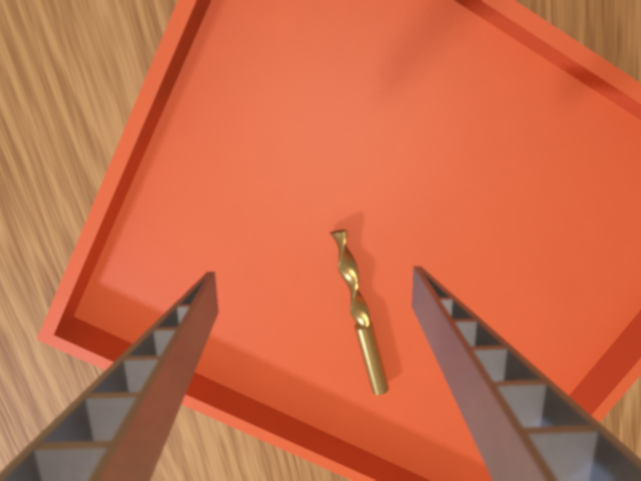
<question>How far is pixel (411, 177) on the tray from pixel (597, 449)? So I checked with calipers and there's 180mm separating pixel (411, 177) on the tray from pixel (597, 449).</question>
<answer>180mm</answer>
